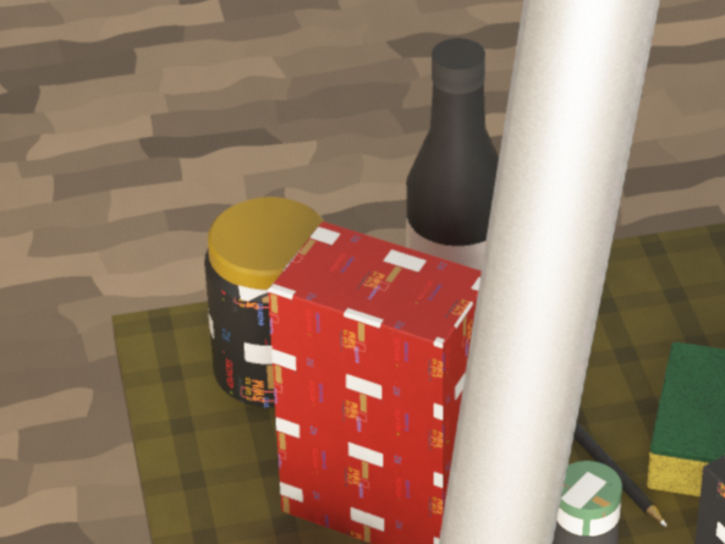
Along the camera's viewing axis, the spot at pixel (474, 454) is 856 millimeters out.
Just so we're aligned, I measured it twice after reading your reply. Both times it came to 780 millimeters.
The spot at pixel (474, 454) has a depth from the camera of 780 millimeters.
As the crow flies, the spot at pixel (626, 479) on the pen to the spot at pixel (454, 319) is 181 millimeters.
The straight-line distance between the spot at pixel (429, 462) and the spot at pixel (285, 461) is 90 millimeters.
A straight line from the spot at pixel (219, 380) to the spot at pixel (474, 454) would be 544 millimeters long.
